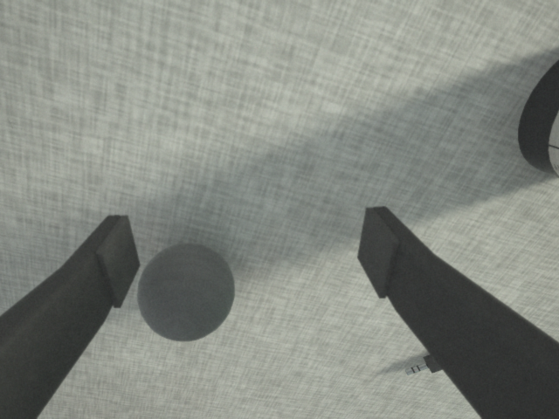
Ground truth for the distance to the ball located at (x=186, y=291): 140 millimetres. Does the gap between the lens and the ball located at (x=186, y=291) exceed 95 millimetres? Yes
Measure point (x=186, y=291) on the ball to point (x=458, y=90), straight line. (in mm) 163 millimetres
